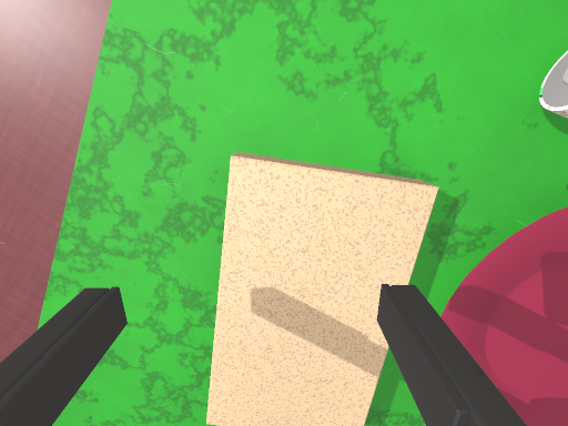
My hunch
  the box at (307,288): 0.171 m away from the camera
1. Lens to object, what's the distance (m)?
0.137 m
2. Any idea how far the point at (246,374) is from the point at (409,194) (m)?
0.126 m
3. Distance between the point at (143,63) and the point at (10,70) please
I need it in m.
0.063 m
